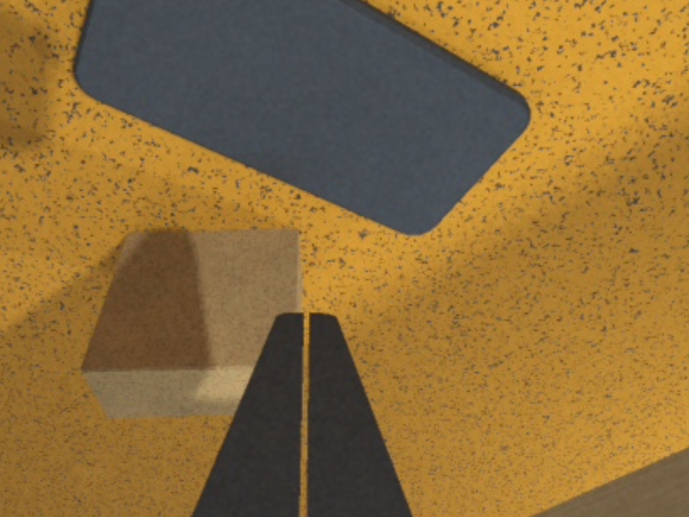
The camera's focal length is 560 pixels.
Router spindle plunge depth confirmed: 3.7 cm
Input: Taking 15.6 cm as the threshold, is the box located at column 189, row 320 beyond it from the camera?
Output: yep
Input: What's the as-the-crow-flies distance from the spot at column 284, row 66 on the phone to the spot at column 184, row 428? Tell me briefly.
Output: Straight line: 27.4 cm.
